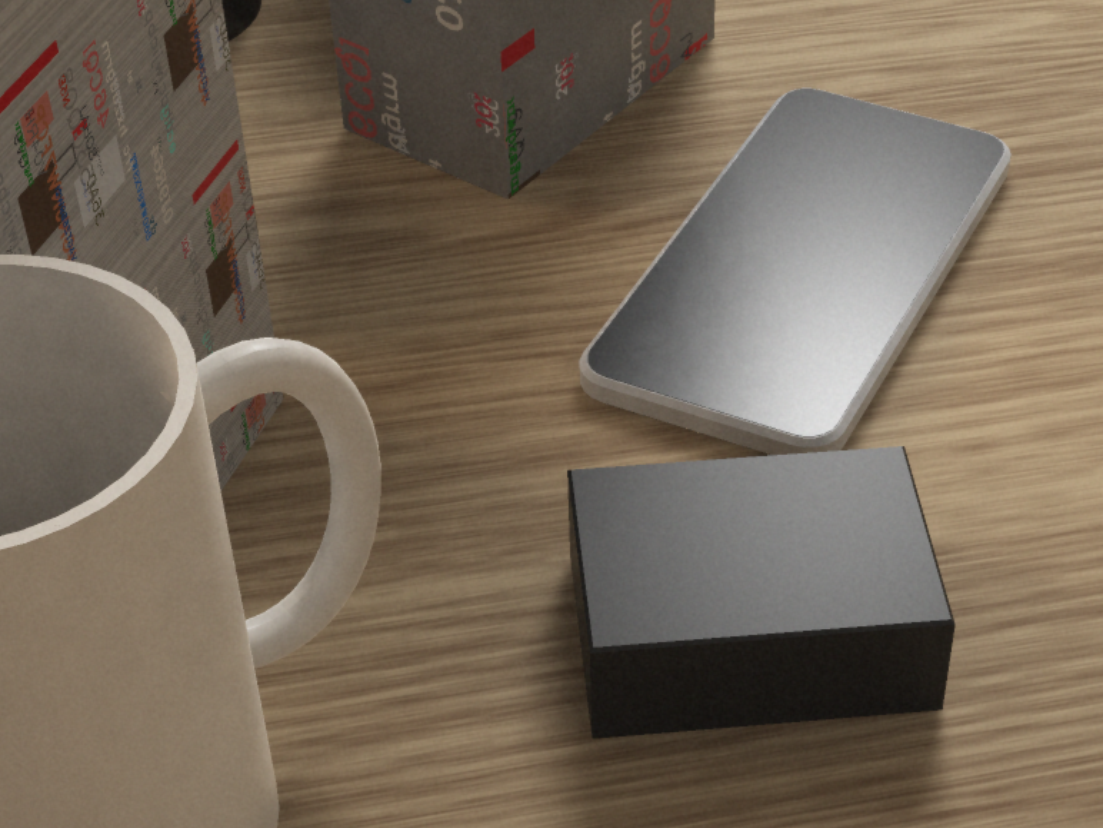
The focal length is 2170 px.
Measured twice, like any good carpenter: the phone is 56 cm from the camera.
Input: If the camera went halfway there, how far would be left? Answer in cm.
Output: 28 centimeters
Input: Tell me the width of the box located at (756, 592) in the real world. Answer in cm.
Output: 7.7 centimeters
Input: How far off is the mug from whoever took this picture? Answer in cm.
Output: 35.5 centimeters
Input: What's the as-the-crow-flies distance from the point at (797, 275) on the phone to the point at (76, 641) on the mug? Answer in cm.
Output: 25.9 centimeters
